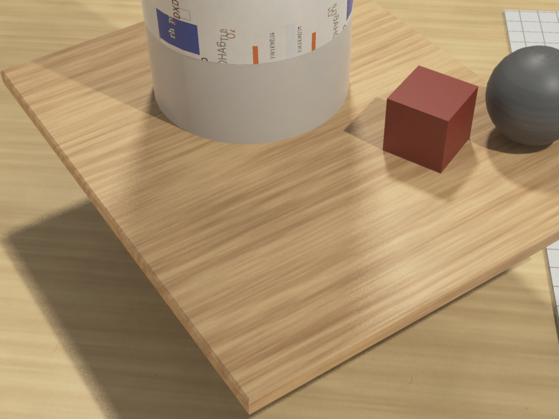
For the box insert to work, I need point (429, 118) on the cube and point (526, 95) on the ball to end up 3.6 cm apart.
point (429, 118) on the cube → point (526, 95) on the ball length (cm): 3.8
